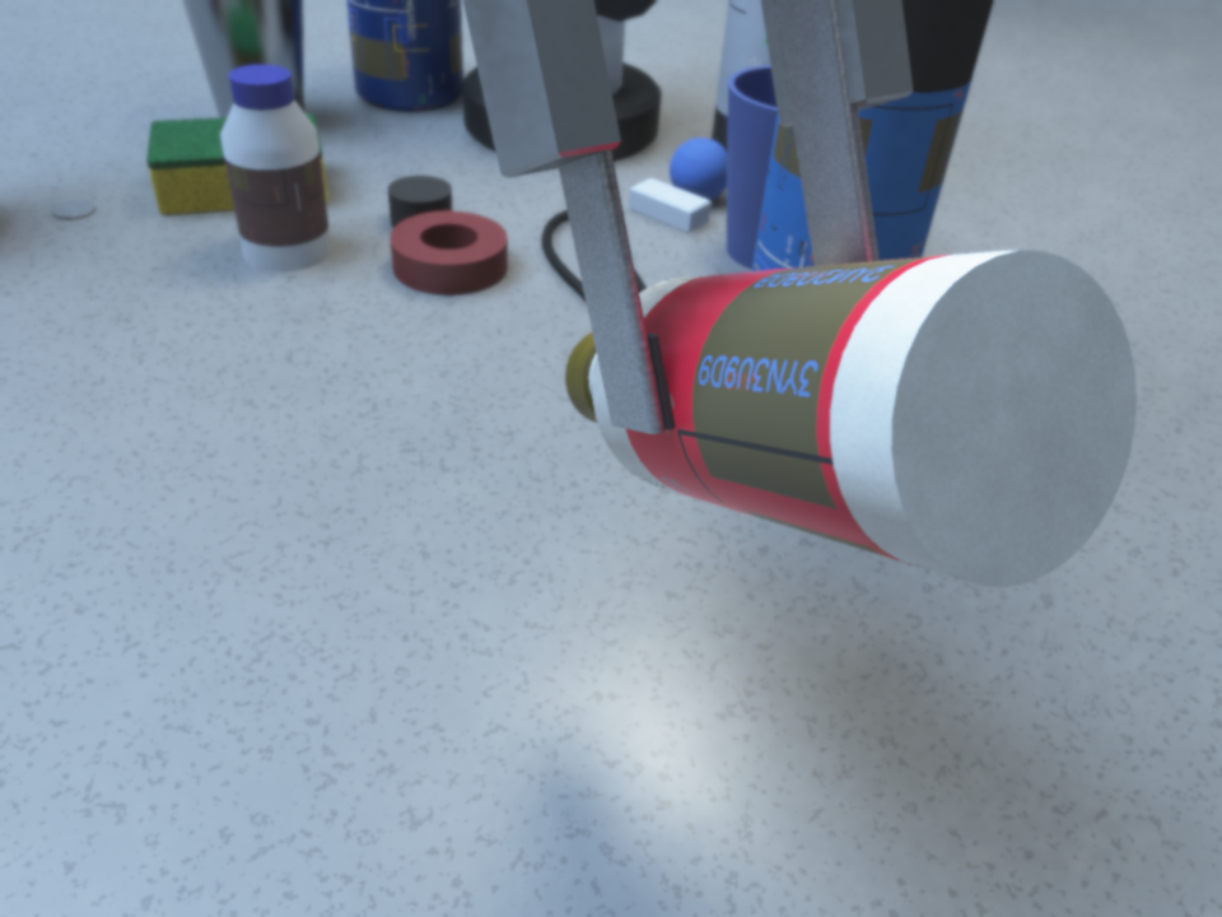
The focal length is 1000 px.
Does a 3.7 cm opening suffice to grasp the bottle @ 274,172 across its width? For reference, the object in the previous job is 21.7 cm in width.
Nope
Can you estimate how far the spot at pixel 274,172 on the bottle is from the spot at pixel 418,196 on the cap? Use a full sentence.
The straight-line distance between the spot at pixel 418,196 on the cap and the spot at pixel 274,172 on the bottle is 9.2 cm.
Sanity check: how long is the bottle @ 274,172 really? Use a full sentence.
The overall length of the bottle @ 274,172 works out to 10.4 cm.
